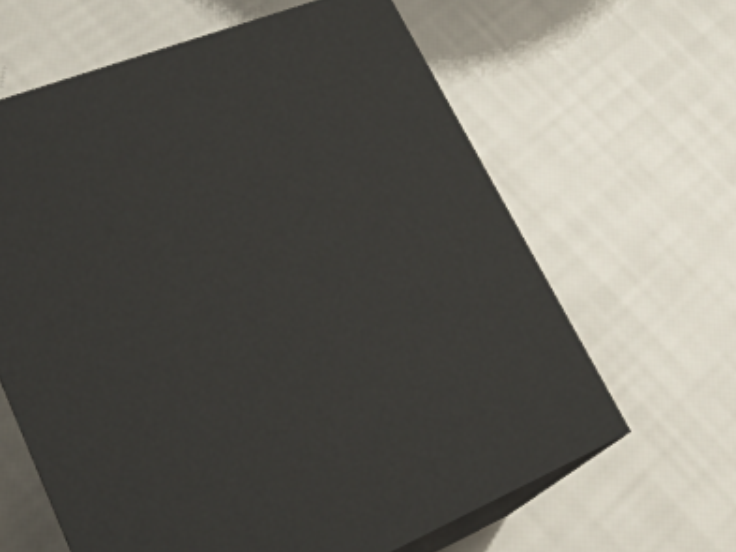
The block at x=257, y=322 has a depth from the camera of 11 cm.
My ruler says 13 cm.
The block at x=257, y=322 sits 13 cm from the camera.
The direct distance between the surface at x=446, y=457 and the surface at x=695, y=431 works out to 8 cm.
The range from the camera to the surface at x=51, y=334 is 13 cm.
